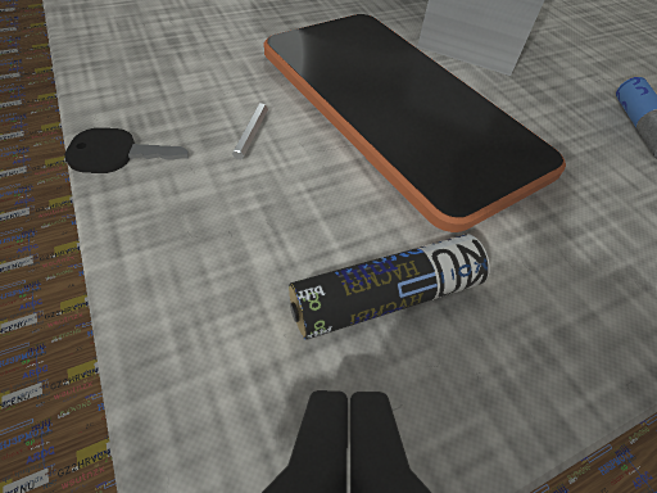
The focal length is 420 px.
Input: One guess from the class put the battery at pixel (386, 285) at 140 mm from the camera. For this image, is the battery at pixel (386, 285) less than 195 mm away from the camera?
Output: Yep
